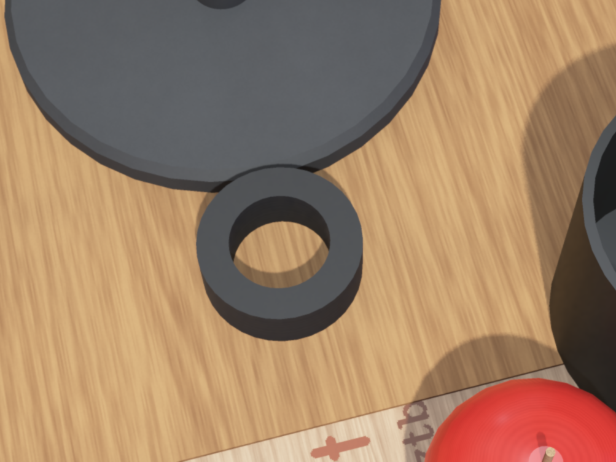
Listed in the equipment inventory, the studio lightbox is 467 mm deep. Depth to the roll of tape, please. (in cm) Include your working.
Actual size ≈ 5.2 cm
Opposite edges: (196, 254), (362, 254)
Size in pixels = 362 − 196 = 166 px
Focal length ≈ 1450 px
Distance from the camera = focal length × actual size / size in pixels = 1450 × 5.2 / 166 = 45.4 cm
